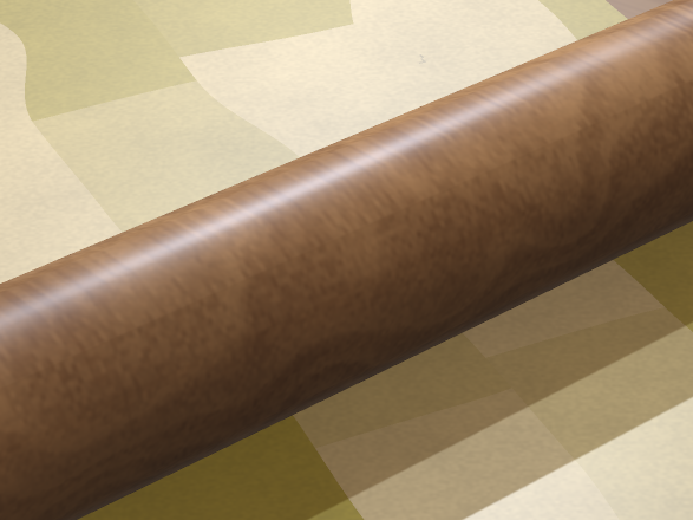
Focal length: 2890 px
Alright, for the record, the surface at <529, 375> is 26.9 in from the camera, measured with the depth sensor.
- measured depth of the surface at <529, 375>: 26.9 in.
